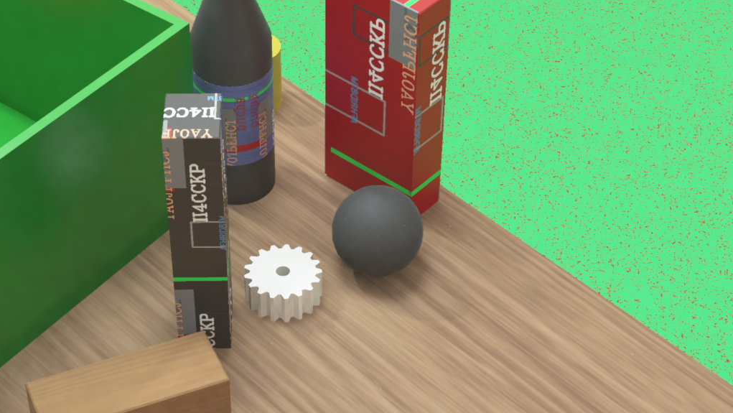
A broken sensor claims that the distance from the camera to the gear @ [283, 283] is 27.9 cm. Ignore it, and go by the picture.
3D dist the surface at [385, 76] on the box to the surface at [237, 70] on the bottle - 10.6 cm
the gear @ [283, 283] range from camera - 123.2 cm
